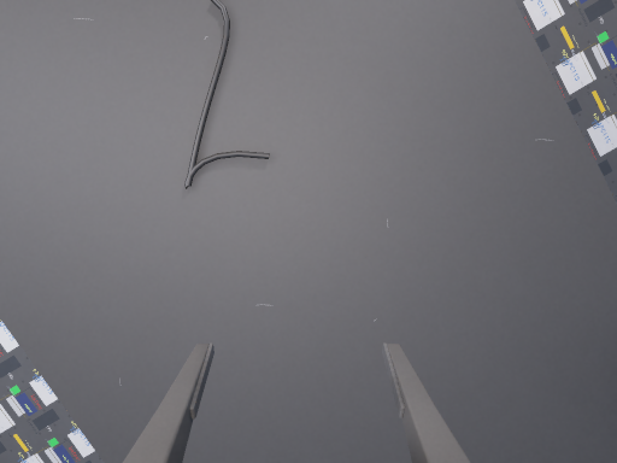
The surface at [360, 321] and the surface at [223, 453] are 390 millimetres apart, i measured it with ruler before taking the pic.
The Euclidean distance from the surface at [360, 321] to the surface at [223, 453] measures 390 millimetres.
